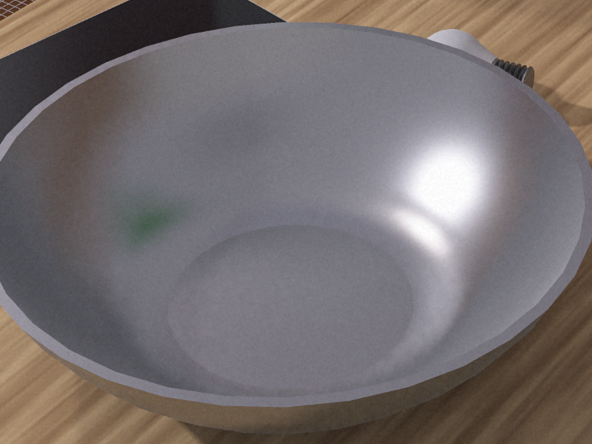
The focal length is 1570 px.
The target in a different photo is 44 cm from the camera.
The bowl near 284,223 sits 46 cm from the camera.
